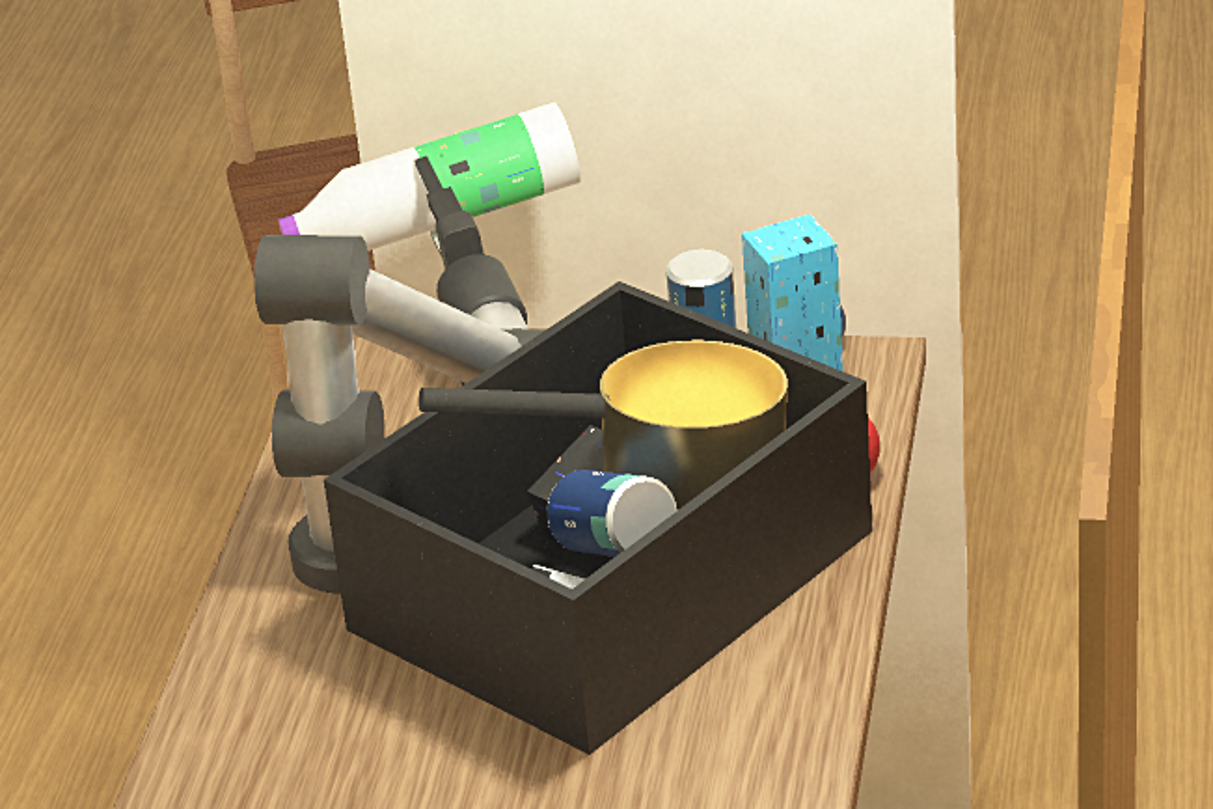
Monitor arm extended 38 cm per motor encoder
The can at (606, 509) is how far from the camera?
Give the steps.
Real span: about 7.0 cm
Edges: (606, 553), (615, 474)
Span in the image = sqrt((615 - 606)^2 + (553 - 474)^2) = 80 px
Focal length: about 3440 px
Depth = focal length * real span / span in the image = 3440 * 7.0 / 80 = 301.0 cm
